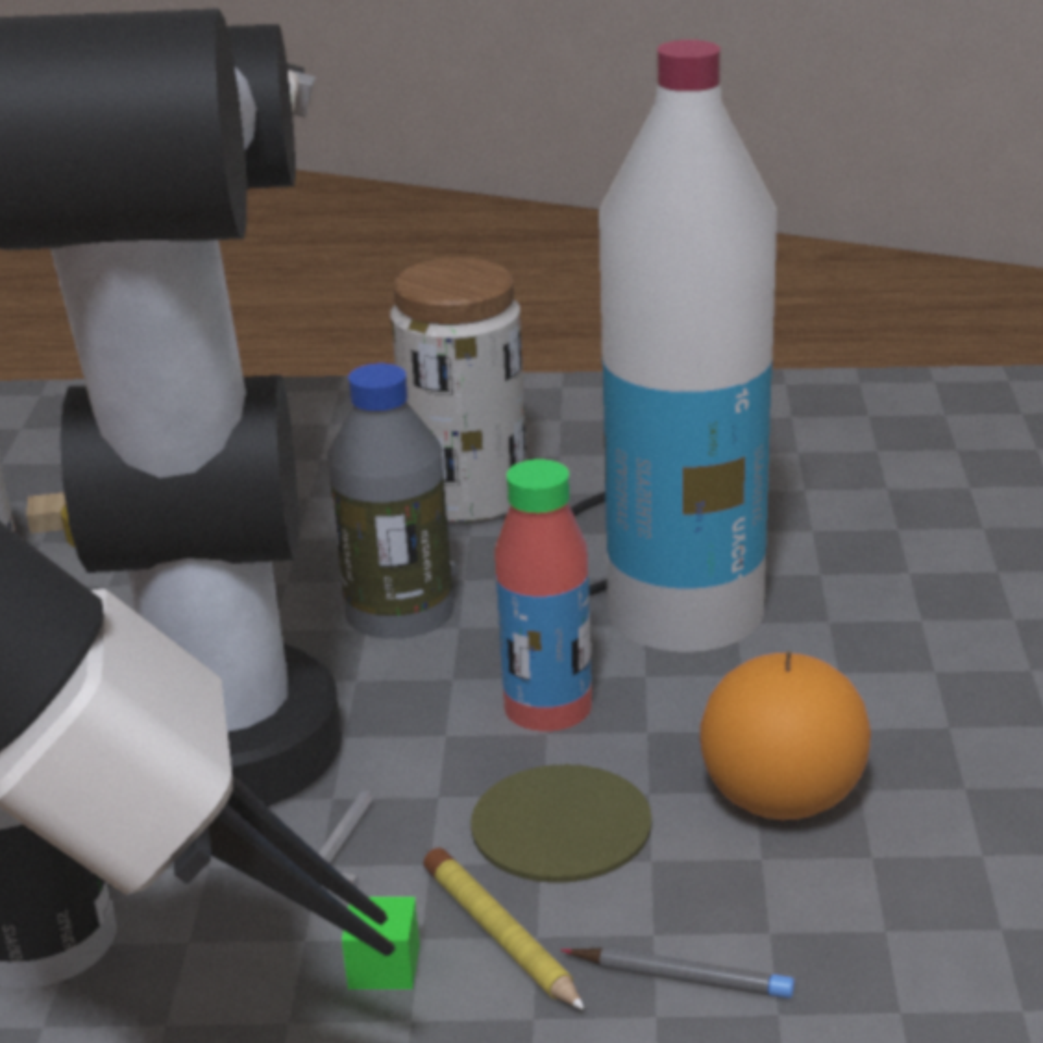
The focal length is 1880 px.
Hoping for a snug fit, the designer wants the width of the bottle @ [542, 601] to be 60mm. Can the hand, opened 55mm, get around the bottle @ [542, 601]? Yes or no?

yes

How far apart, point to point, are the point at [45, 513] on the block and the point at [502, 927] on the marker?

482mm

